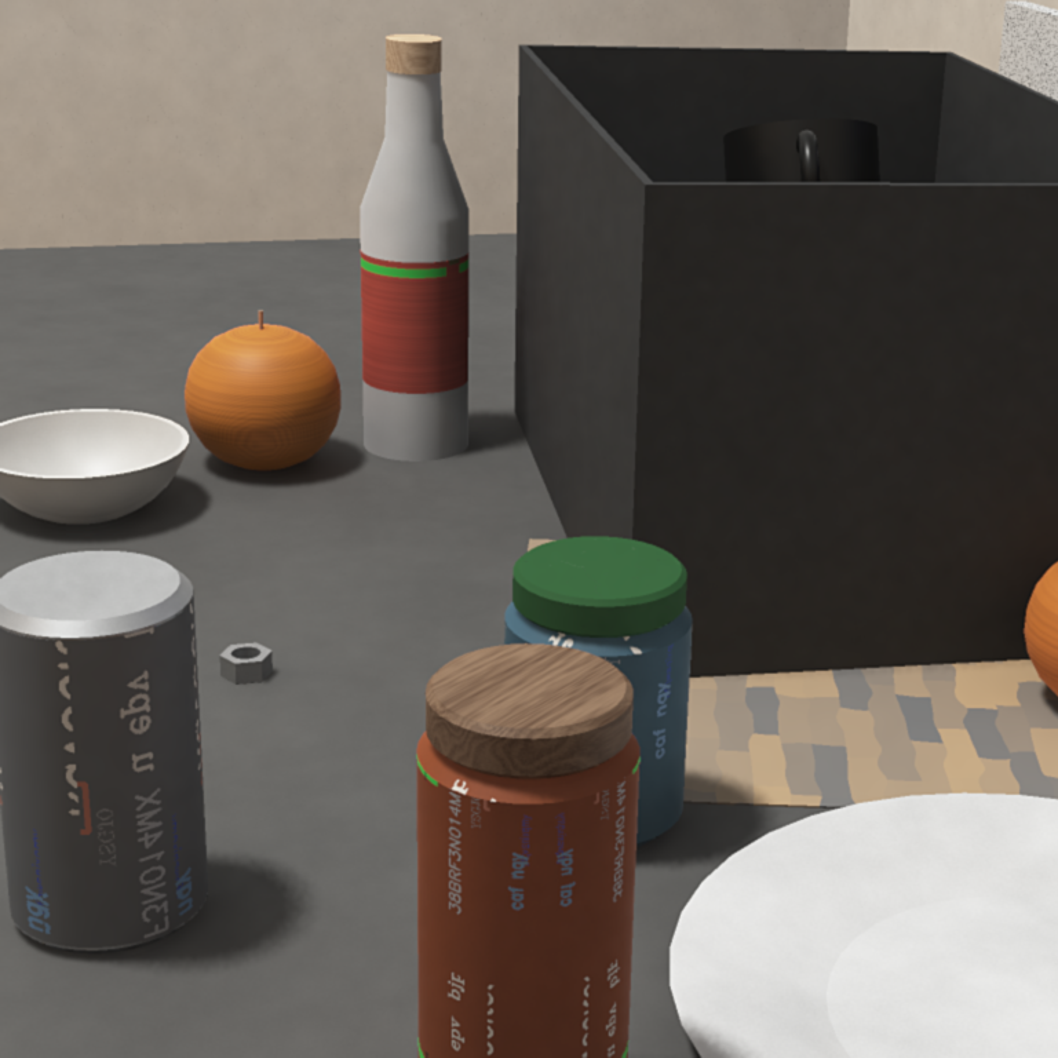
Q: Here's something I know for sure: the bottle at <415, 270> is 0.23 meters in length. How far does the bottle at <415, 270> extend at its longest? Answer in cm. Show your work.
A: Physical span = 23.0 cm (from the question)
There's nothing to calculate: the length is 23.0 cm.
